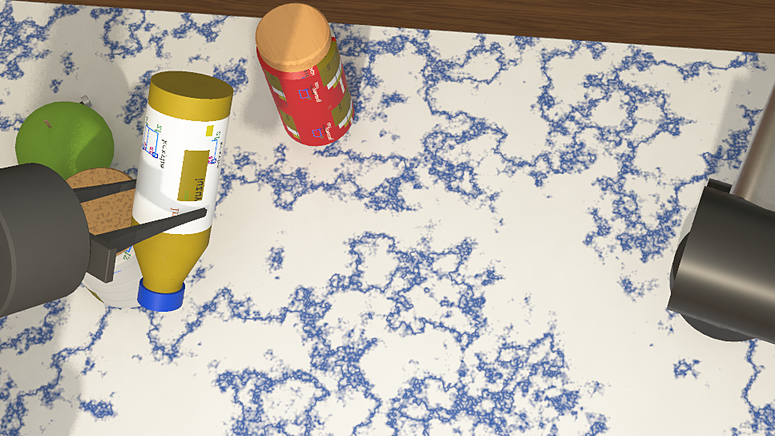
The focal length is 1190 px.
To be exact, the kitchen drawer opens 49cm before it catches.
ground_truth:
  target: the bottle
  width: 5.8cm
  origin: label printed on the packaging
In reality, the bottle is 5.8cm wide.
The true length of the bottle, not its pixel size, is 18.6cm.
